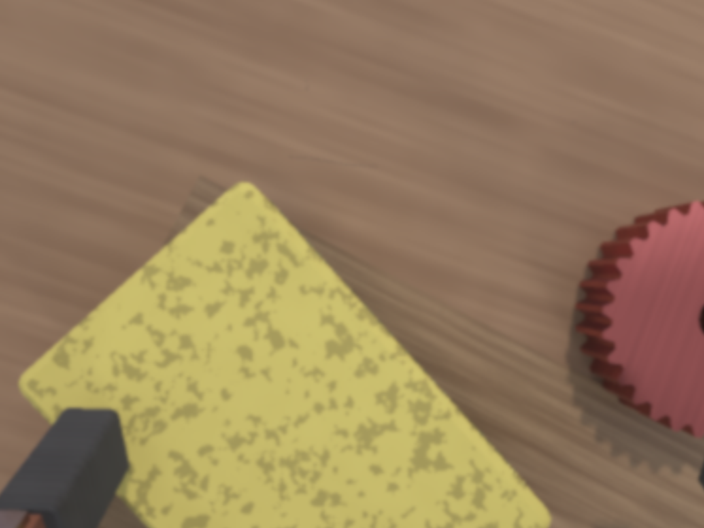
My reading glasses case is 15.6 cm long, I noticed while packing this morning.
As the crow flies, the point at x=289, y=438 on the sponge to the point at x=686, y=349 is 9 cm.
